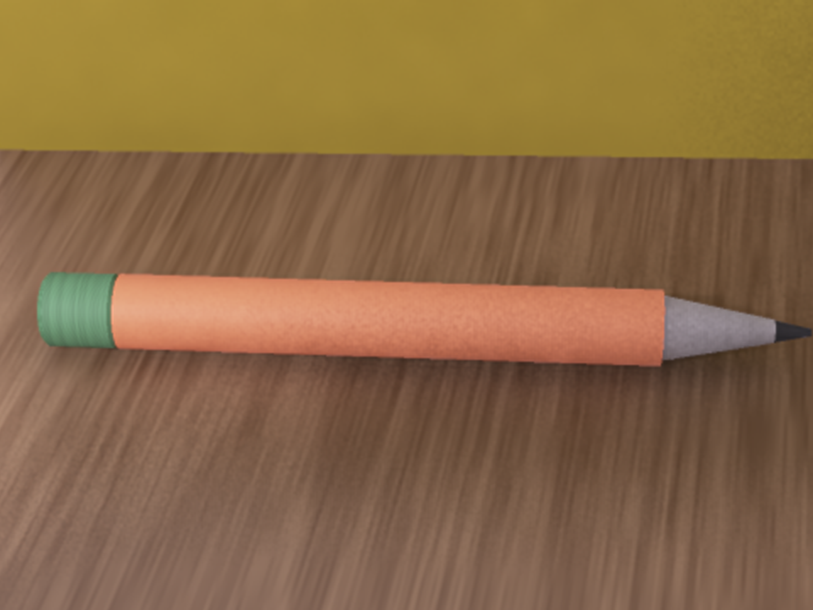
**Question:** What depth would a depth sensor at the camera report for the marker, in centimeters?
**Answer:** 32.3 cm.

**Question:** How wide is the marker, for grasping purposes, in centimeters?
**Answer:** 1.4 cm.

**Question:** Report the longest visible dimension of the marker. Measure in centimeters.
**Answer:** 14.5 cm.

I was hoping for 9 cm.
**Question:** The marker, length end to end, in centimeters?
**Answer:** 14.5 cm.

